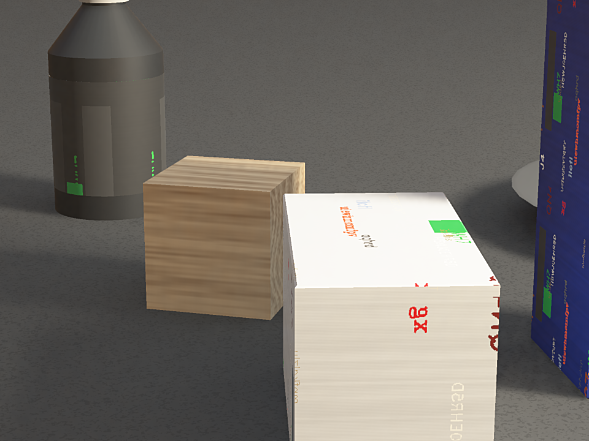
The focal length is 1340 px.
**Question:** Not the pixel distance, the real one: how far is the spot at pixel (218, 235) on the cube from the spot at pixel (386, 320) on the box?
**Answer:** ~8 in.

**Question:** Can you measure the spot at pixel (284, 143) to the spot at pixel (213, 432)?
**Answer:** ~20.9 in.

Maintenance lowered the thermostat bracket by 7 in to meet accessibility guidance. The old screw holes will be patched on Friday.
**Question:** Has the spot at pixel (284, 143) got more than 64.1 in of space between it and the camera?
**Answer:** No.

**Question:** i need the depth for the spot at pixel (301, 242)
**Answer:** ~19 in.

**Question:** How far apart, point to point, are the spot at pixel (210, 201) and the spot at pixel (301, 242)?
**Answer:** ~5.9 in.

